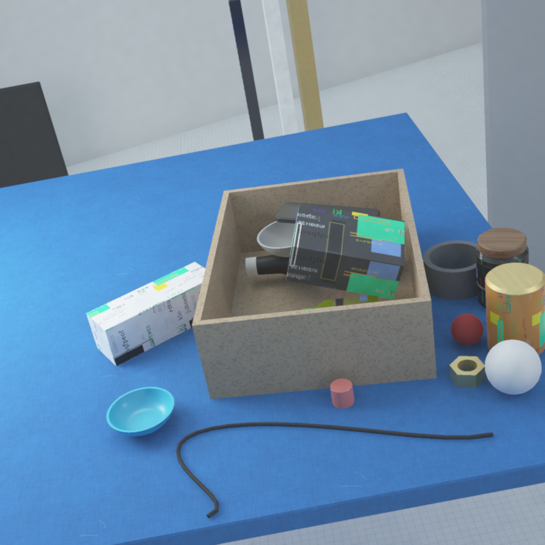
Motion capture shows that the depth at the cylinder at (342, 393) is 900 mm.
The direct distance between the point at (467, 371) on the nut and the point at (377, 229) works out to 216 mm.
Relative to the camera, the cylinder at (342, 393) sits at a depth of 900 mm.
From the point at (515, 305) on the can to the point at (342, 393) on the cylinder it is 211 mm.
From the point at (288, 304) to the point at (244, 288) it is 83 mm.
